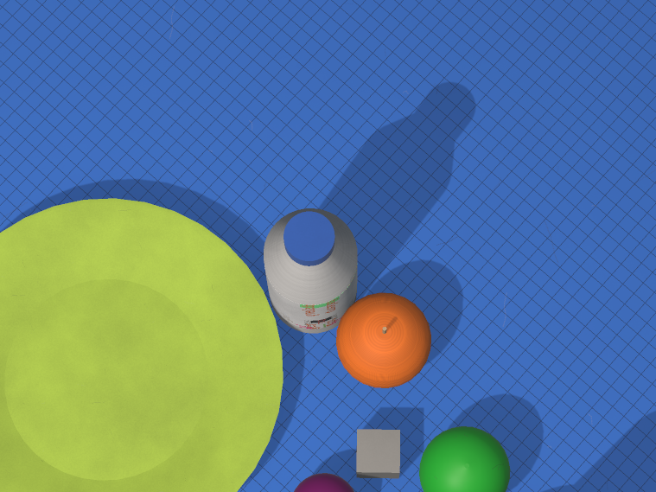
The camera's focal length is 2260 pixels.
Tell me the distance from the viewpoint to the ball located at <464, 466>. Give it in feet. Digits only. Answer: 4.5
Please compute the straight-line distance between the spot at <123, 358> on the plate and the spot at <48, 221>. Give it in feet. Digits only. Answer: 0.3
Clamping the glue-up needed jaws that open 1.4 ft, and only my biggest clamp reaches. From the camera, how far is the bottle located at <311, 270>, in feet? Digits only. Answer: 4.4
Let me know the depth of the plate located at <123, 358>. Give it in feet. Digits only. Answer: 4.8
